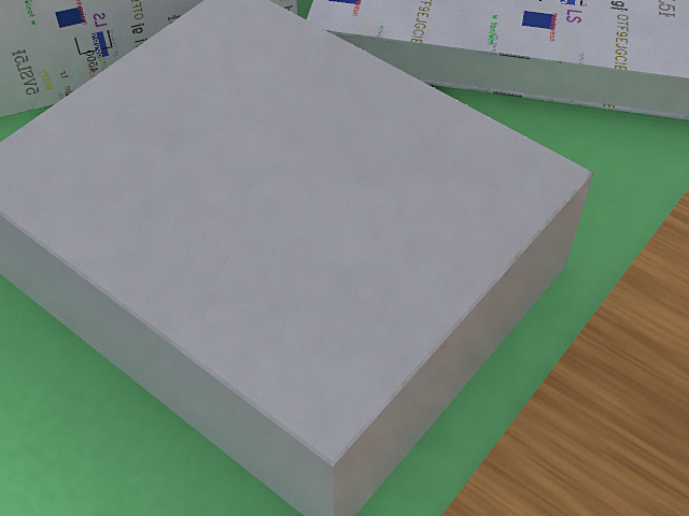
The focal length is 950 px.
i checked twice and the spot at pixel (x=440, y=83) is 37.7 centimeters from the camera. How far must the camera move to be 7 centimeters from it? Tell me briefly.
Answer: That comes to 30.7 centimeters.
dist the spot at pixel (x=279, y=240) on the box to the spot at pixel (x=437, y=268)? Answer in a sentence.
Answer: Going straight from the spot at pixel (x=279, y=240) on the box to the spot at pixel (x=437, y=268) covers 4.5 centimeters.
